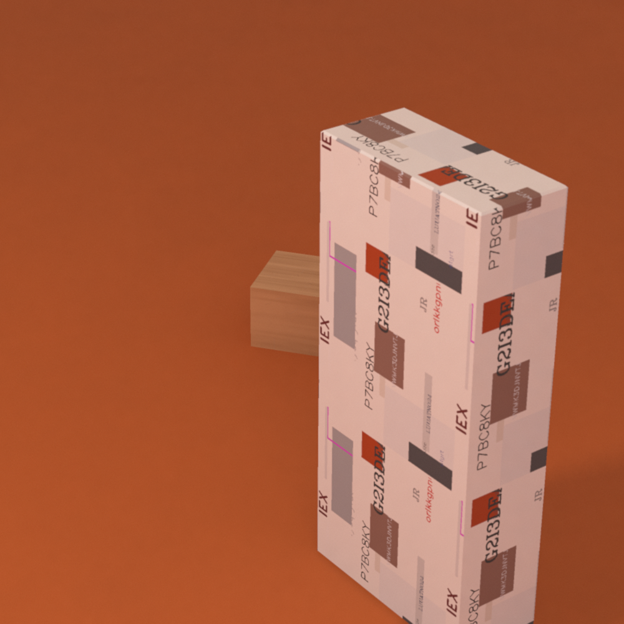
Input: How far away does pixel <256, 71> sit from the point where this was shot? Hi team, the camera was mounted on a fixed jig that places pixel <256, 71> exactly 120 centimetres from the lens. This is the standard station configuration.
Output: Pixel <256, 71> is at a depth of 120 centimetres.
